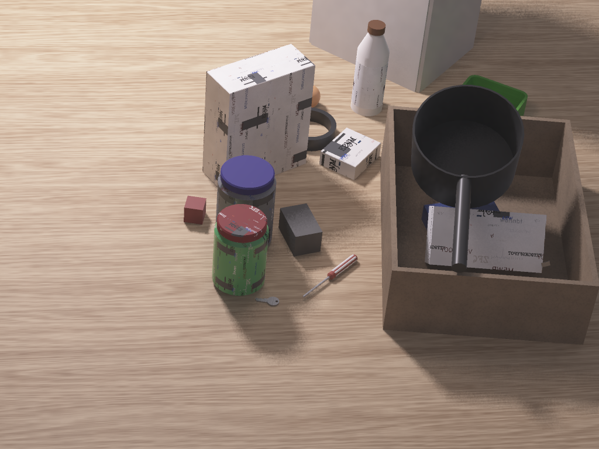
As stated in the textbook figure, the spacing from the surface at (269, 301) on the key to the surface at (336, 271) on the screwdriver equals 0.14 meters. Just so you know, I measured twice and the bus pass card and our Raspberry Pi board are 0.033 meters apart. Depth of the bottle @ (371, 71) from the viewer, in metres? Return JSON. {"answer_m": 2.91}
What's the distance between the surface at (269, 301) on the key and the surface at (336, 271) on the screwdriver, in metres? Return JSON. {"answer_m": 0.14}
